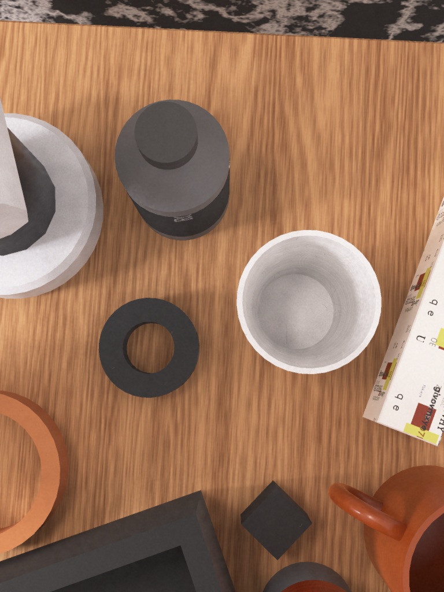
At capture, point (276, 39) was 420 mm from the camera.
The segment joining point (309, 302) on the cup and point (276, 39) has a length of 148 mm.
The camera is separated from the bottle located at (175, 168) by 311 mm.
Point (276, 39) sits 420 mm from the camera.
